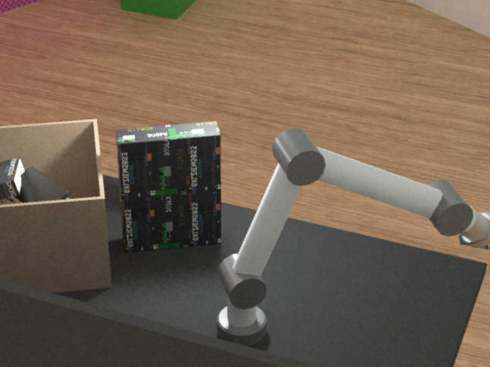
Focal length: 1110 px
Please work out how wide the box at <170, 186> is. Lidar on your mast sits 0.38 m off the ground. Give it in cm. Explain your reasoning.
Depth ≈ 226.8 cm
Edge pixels: (120, 190), (220, 183)
Span in pixels = √((220 − 120)² + (190 − 183)²) = 100 px
True span = depth × span in pixels / focal length = 226.8 × 100 / 1110 = 20.4 cm
